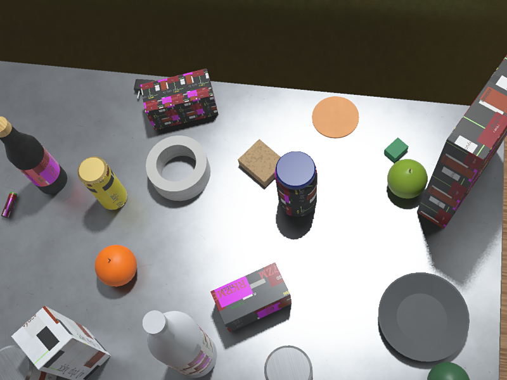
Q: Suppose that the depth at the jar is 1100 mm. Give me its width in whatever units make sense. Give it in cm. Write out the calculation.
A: Depth = 110.0 cm (as stated)
Edges: (275, 183), (317, 183)
Apparent size = 317 - 275 = 42 px
Focal length ≈ 630 px
Physical size = depth · apparent size / focal length = 110.0 · 42 / 630 = 7.3 cm
